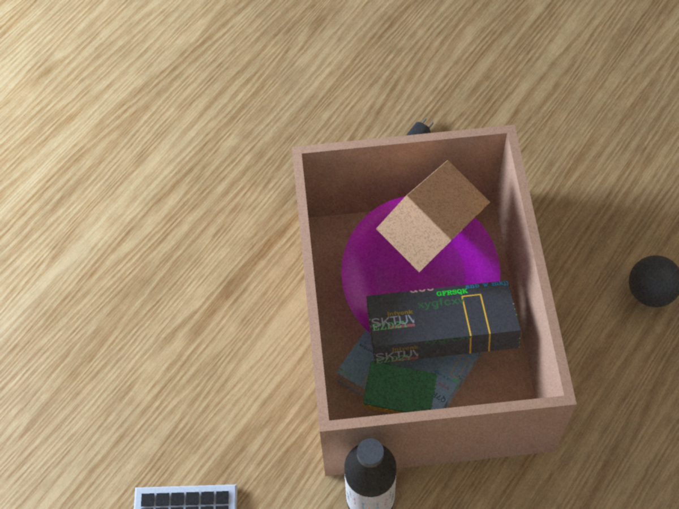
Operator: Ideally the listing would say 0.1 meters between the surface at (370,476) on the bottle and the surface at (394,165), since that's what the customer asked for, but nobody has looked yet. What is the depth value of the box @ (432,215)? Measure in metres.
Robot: That's 1.34 meters.
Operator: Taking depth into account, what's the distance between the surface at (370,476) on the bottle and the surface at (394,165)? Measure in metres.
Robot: The distance is about 0.45 meters.
